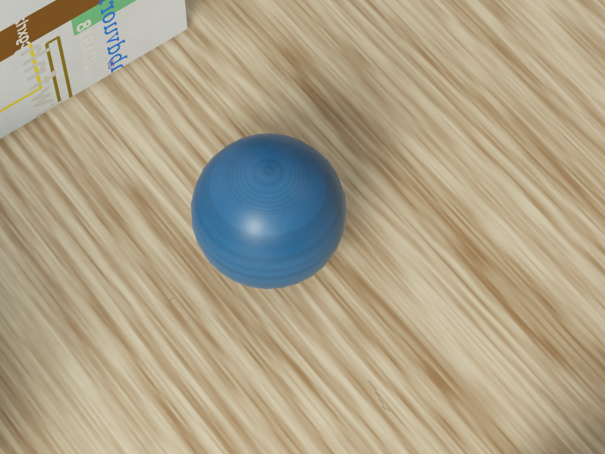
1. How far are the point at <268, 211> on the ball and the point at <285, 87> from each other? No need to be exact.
About 6cm apart.
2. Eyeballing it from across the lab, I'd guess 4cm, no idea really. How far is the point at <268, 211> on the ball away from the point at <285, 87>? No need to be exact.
About 6cm.
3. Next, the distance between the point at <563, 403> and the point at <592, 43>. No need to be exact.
Straight line: 9cm.
